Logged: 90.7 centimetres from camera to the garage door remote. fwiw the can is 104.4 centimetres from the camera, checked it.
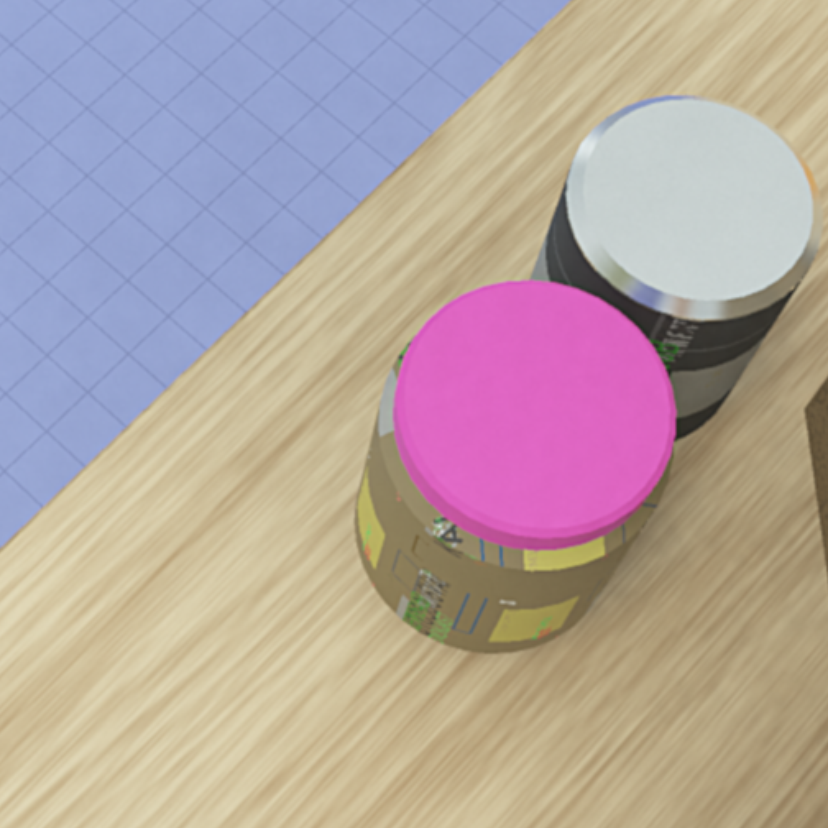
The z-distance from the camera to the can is 104.4 centimetres.
